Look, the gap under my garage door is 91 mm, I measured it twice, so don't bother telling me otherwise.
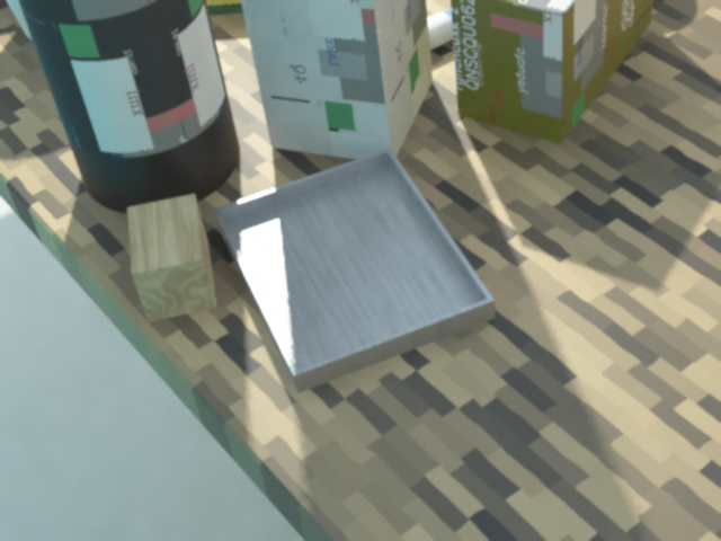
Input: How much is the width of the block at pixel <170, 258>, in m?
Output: 0.038 meters
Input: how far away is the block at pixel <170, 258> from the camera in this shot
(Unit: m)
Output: 0.577 meters
